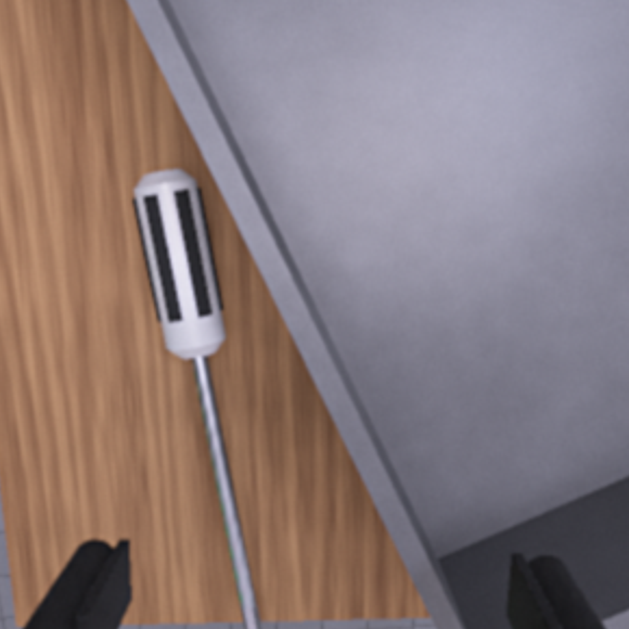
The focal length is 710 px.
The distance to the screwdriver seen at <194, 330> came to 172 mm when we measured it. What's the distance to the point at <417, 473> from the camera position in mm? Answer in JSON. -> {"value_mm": 192}
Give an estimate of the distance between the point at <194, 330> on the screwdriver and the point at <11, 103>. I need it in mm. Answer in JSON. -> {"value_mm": 73}
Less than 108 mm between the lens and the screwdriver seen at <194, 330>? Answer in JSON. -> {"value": false}
